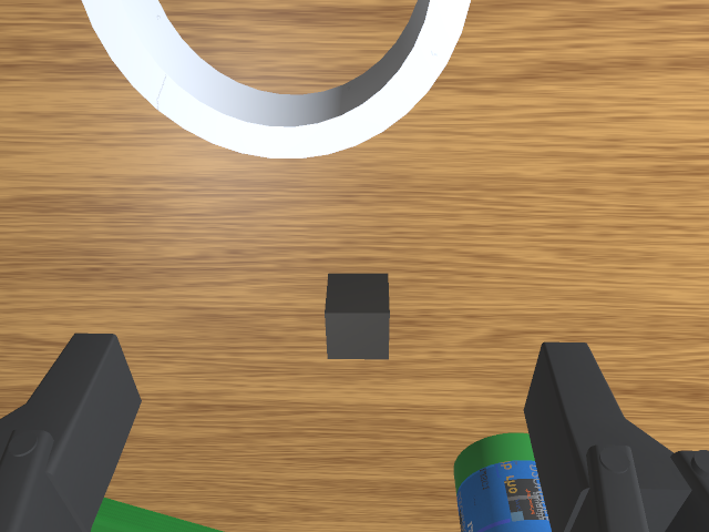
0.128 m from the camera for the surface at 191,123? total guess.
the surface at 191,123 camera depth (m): 0.163
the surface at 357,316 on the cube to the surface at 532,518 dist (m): 0.117
